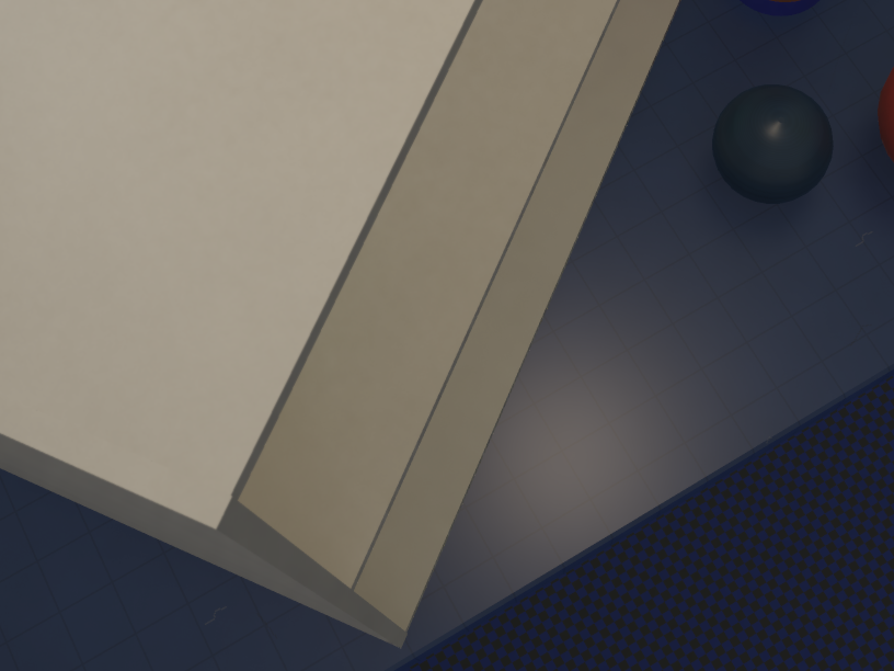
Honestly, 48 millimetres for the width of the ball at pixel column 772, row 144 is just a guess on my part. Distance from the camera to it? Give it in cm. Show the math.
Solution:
Physical size ~ 5.5 cm
Opposite edges: (712, 144), (833, 144)
Apparent size = 833 - 712 = 121 px
Focal length ~ 1440 px
Depth = focal length * physical size / apparent size = 1440 * 5.5 / 121 = 65.5 cm
